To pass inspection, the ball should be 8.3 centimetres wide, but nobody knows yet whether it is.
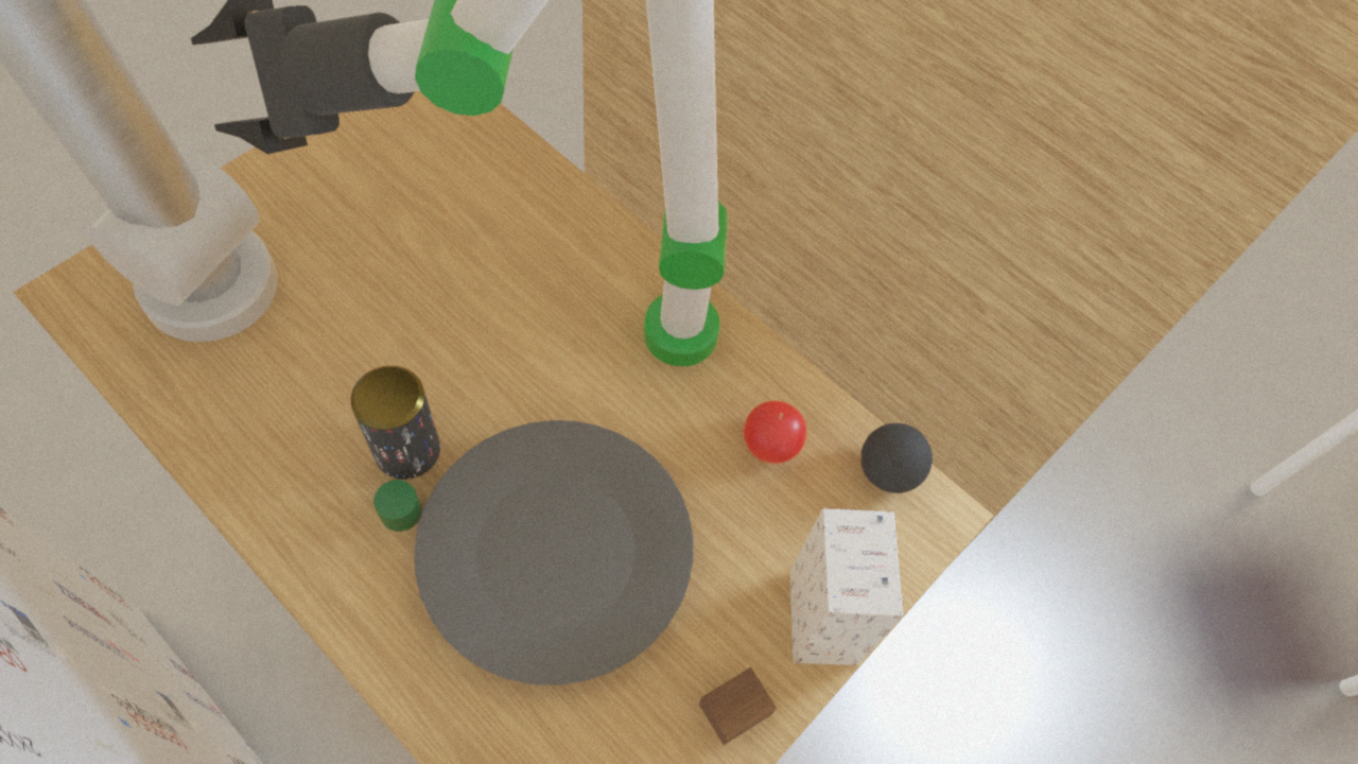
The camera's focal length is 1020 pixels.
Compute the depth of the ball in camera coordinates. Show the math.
True span ≈ 6.9 cm
Opposite edges: (871, 432), (921, 482)
Span in pixels = √((921 - 871)² + (482 - 432)²) = 71 px
Depth = focal length × true span / span in pixels = 1020 × 6.9 / 71 = 99.1 cm
